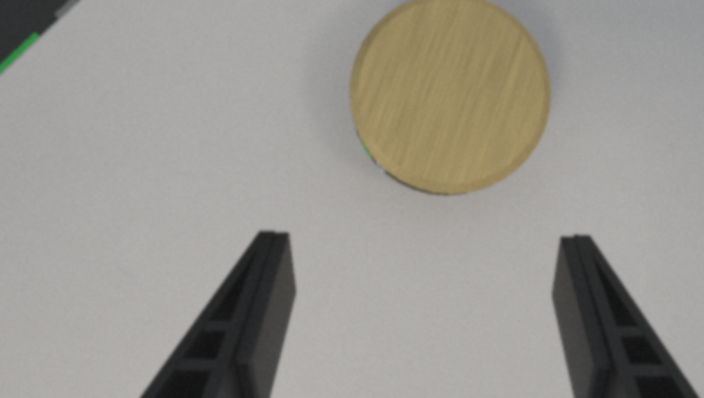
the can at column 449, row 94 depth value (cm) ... 26.8
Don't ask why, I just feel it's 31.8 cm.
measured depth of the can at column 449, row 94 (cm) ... 26.8
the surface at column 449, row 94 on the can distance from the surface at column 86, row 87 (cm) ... 16.4
